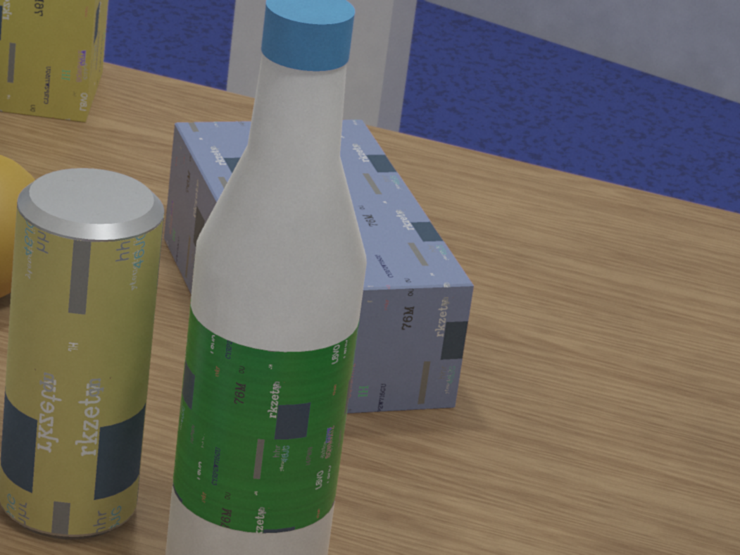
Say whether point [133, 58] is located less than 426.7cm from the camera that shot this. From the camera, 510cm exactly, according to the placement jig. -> No
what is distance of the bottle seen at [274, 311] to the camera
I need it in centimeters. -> 124.7cm
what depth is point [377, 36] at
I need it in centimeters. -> 387cm
